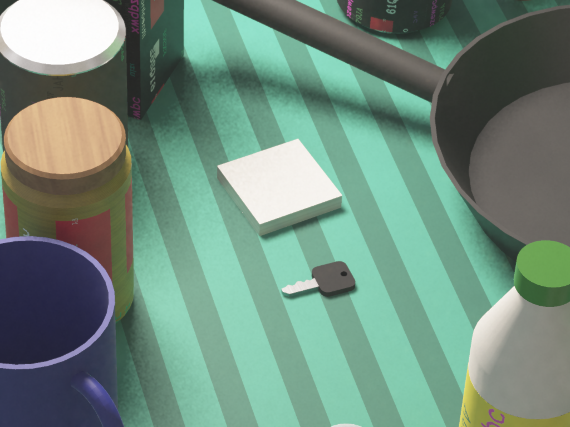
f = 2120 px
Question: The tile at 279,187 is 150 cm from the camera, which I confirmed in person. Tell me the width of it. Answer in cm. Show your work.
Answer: Distance = 150.0 cm, as given
Opposite edges: (235, 202), (322, 171)
Apparent size = √((322 − 235)² + (202 − 171)²) = 92 px
Physical size = distance × apparent size / focal length = 150.0 × 92 / 2120 = 6.5 cm
